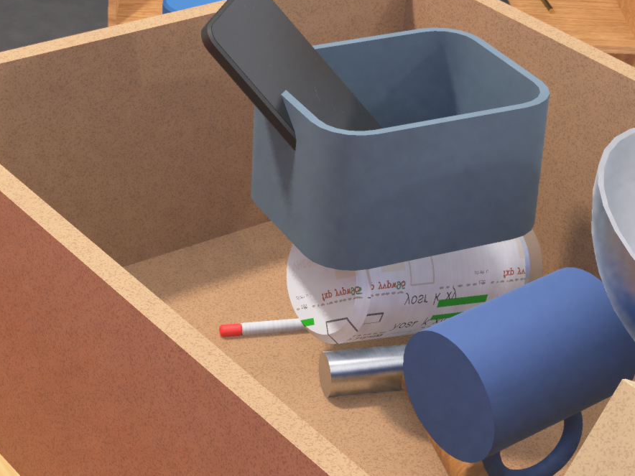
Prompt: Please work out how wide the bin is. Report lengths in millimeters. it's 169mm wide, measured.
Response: 169 mm

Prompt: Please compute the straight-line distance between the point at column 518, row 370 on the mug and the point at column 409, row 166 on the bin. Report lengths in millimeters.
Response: 135 mm

